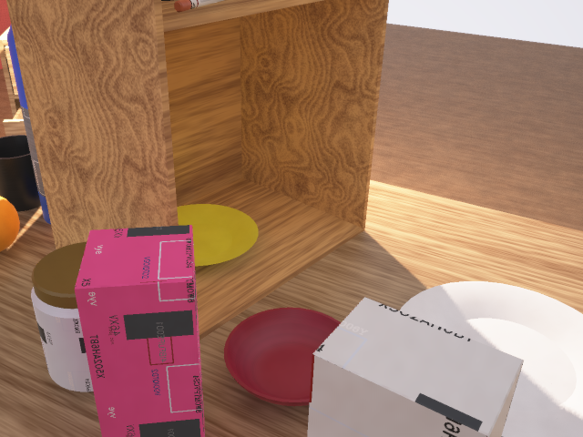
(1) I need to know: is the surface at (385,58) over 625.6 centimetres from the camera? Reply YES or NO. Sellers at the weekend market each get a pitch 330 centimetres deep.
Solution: NO.
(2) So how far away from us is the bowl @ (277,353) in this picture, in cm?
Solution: 56.2 centimetres.
